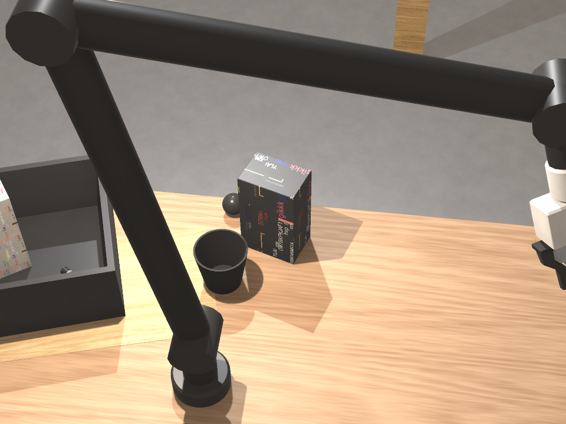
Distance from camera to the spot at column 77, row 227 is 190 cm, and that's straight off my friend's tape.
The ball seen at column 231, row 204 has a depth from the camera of 188.9 cm.
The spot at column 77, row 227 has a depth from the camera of 190 cm.
